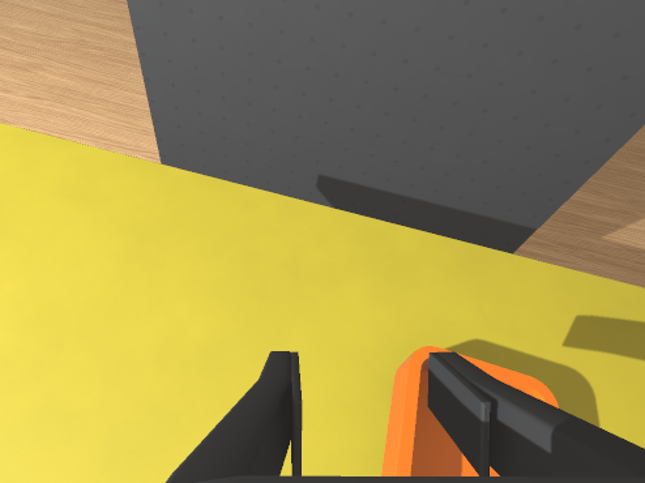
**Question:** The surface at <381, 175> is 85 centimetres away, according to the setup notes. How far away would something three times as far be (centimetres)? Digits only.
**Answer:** 255

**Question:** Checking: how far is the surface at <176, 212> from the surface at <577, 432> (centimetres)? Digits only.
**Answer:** 29.5

